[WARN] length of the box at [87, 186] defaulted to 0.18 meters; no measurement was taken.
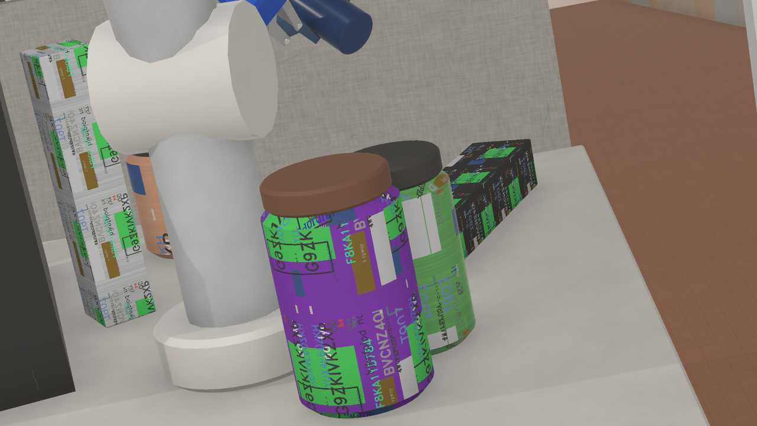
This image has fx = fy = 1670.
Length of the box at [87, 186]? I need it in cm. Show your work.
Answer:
Distance from the camera ≈ 116.2 cm
Edge pixels: (53, 43), (124, 322)
Apparent size = √((124 - 53)² + (322 - 43)²) = 288 px
True size = distance from the camera × apparent size / focal length = 116.2 × 288 / 1670 = 20.0 cm
